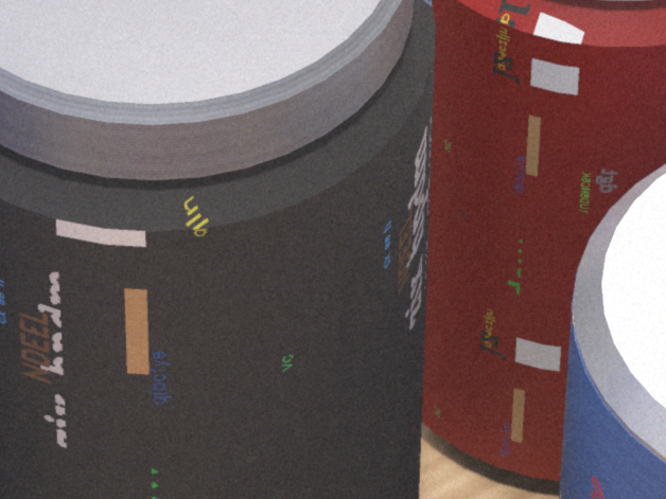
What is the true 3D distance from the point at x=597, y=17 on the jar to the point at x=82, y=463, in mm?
103mm

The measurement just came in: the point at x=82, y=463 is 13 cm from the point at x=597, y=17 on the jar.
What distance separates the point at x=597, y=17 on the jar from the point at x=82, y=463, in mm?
130mm

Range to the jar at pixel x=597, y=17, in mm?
937mm

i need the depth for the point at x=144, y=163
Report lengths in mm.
857mm

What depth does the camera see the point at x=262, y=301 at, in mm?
883mm

